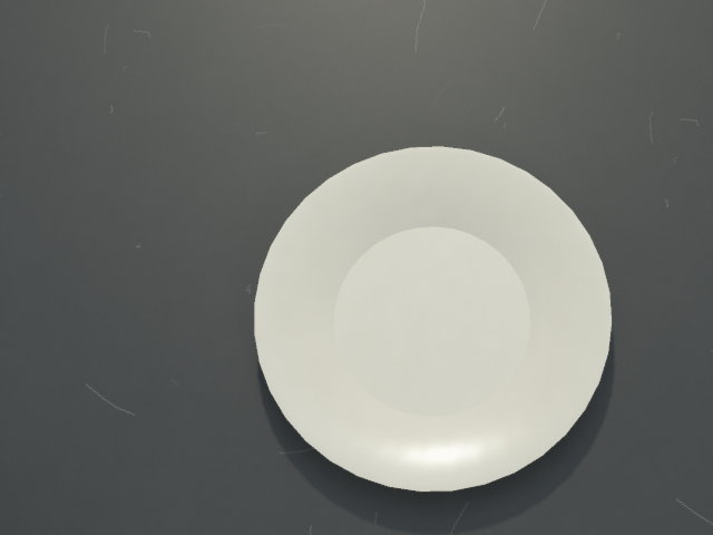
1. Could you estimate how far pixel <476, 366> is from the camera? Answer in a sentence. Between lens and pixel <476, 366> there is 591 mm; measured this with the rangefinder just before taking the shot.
It's 591 mm, as stated.
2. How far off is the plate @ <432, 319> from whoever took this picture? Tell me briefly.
598 mm.
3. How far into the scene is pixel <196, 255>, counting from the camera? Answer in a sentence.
The depth is 618 mm.
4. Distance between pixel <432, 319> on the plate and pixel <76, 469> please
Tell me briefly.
Straight line: 164 mm.
